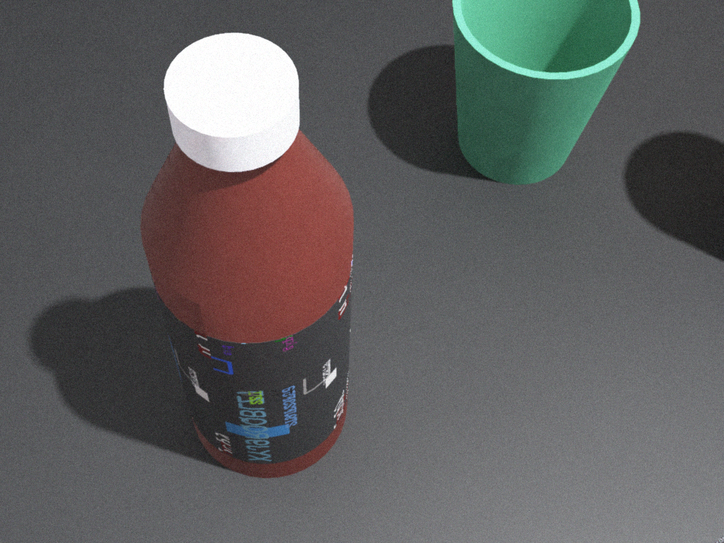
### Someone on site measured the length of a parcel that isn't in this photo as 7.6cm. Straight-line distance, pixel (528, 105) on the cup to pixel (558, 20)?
6cm

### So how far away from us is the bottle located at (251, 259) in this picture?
26.6cm

